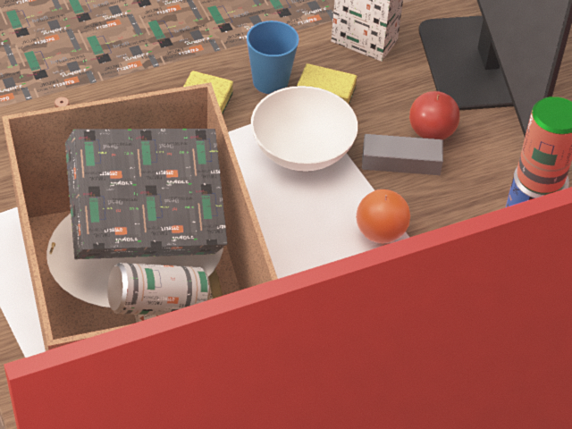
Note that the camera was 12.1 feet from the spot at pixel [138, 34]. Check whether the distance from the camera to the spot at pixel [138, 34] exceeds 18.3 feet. no
